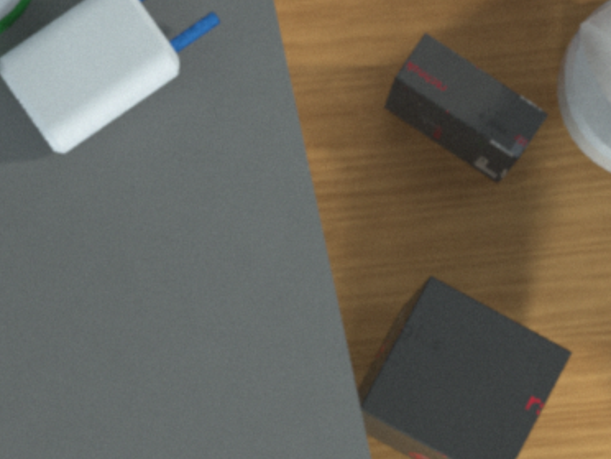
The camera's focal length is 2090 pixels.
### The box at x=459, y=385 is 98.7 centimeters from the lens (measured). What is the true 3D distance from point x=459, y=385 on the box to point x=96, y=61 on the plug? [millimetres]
390 mm

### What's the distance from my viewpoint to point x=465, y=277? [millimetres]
1198 mm

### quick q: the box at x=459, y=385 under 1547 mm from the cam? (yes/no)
yes

